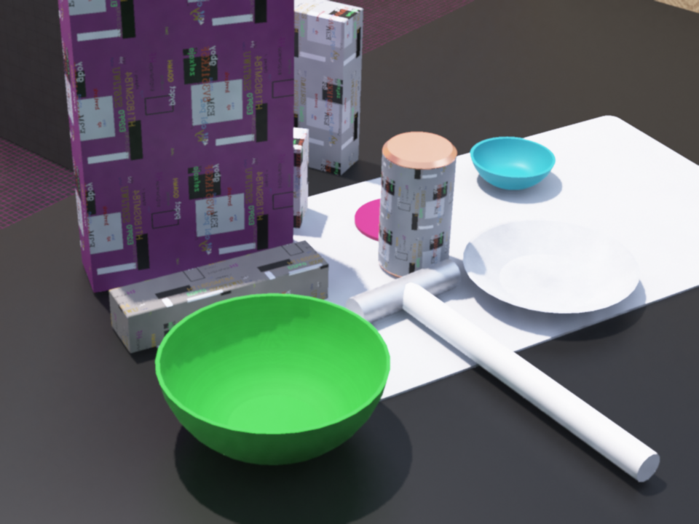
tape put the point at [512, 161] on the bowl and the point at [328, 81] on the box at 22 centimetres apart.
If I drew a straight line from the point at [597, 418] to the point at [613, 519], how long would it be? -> ~9 centimetres
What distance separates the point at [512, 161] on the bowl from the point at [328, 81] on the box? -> 22 centimetres
